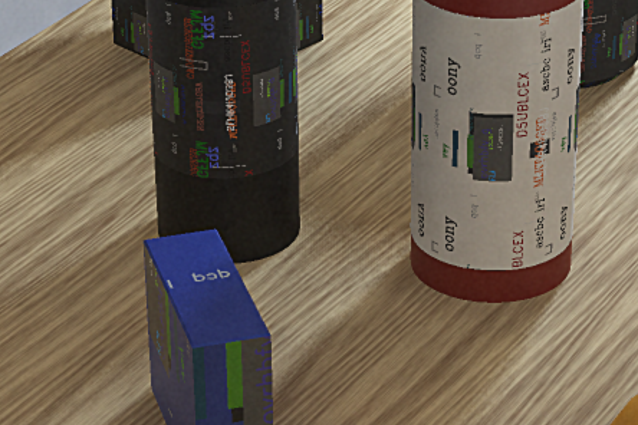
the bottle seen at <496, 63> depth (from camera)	36 inches
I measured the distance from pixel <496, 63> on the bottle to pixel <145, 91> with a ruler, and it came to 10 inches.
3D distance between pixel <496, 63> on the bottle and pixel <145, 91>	10 inches
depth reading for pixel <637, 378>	34 inches
